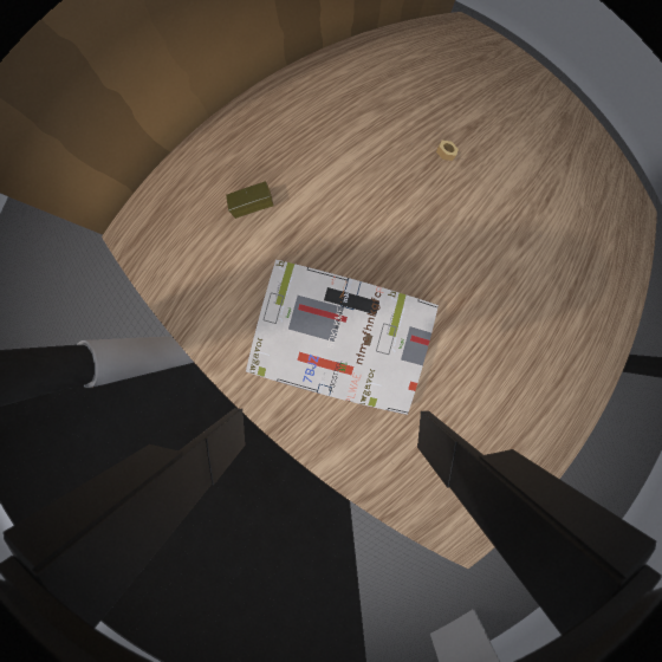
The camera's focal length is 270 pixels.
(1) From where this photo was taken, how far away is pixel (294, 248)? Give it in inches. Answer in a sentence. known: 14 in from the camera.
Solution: Relative to the camera, pixel (294, 248) sits at a depth of 14 in.
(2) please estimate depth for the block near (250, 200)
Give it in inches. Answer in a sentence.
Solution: The range from the camera to the block near (250, 200) is 12.8 in.
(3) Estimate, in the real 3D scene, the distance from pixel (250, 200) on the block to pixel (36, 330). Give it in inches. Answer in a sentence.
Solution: The vector from pixel (250, 200) on the block to pixel (36, 330) has a length of 101.3 in.
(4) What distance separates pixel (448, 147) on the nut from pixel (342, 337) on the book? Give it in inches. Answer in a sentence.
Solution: The segment joining pixel (448, 147) on the nut and pixel (342, 337) on the book has a length of 14.7 in.
